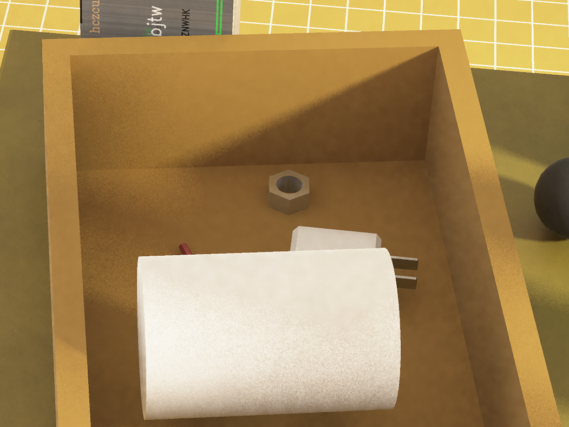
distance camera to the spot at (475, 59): 2626 mm
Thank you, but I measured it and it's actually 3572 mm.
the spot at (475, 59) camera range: 3572 mm
